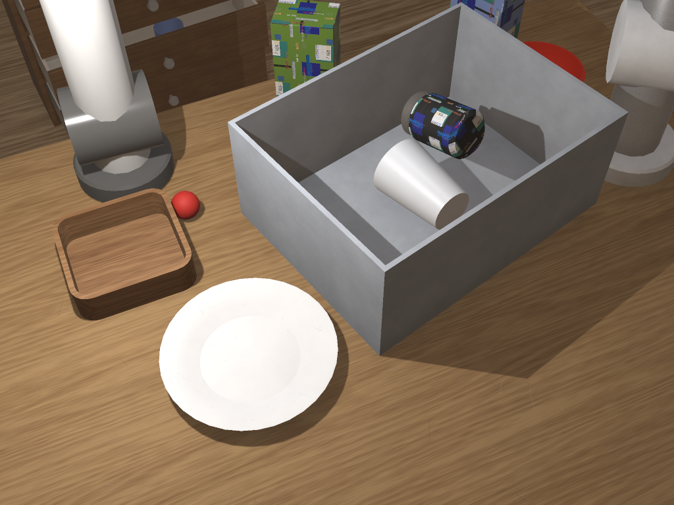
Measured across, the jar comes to 7cm.
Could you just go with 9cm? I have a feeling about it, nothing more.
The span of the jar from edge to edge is 7cm.
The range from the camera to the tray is 110cm.
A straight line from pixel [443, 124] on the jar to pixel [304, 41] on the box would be 26cm long.
